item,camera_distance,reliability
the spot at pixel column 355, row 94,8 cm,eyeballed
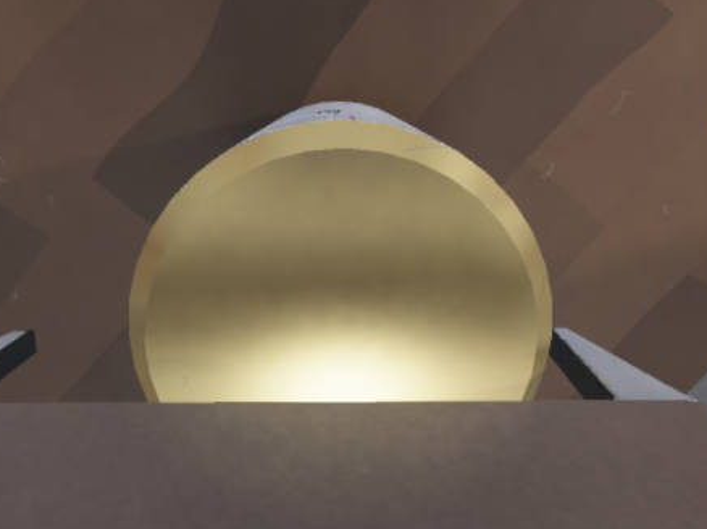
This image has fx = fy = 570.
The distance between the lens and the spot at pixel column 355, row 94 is 19 cm.
